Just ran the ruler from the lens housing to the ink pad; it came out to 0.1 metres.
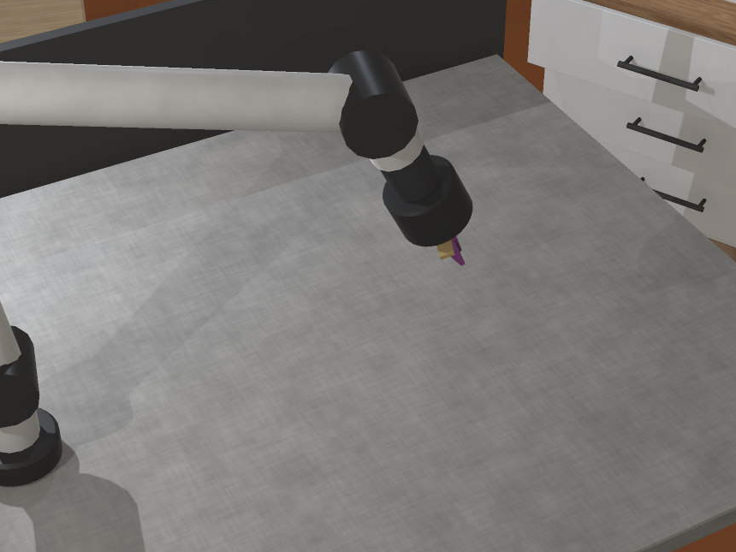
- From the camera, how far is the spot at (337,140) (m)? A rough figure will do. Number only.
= 2.2
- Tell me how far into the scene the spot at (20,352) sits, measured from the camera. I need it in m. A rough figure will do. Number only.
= 1.6
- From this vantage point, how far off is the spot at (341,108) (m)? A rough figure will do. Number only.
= 1.5
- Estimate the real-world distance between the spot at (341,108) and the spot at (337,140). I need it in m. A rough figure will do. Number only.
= 0.7
